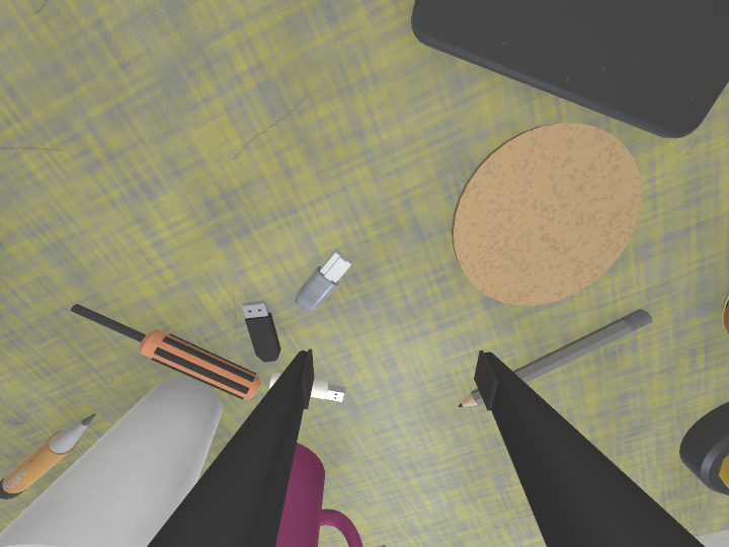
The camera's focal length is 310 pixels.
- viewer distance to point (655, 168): 16.8 centimeters.
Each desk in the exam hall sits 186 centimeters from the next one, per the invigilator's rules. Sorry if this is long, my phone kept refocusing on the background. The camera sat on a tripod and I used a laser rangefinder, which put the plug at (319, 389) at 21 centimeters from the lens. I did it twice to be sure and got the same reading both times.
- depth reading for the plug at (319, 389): 21 centimeters.
